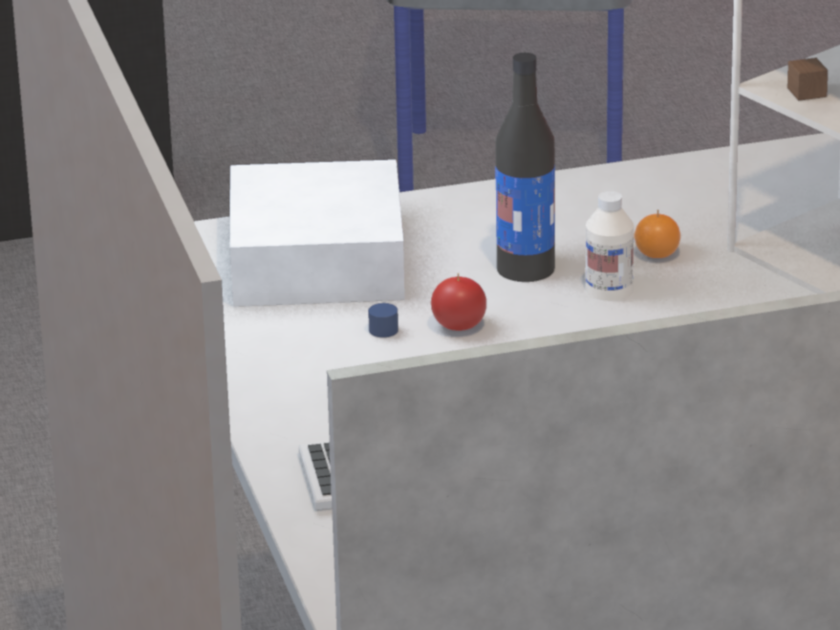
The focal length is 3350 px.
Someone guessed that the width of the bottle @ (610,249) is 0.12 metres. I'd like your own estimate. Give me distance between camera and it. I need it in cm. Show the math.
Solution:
Real span ≈ 5.9 cm
Endpoints: (586, 246), (633, 246)
Apparent span = 633 − 586 = 47 px
Distance from the camera = focal length × real span / apparent span = 3350 × 5.9 / 47 = 420.5 cm
